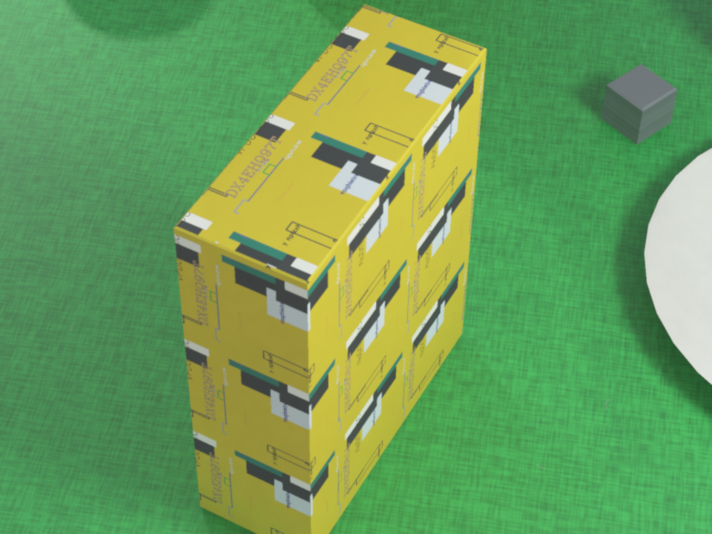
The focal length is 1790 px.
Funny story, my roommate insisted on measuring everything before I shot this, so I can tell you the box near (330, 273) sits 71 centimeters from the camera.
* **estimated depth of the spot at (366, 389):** 81 centimeters
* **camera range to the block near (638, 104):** 101 centimeters
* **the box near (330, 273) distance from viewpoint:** 71 centimeters
